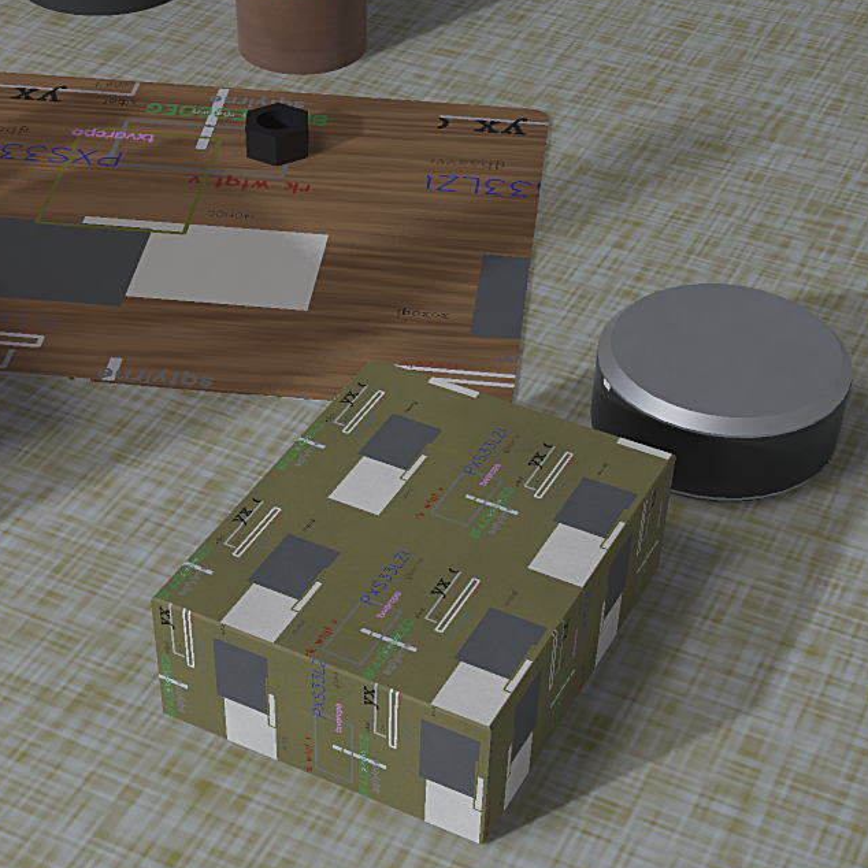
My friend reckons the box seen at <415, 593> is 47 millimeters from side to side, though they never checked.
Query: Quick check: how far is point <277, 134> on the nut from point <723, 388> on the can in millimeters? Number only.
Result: 253
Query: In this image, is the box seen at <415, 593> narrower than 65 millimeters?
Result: No.
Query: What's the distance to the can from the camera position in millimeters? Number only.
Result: 592
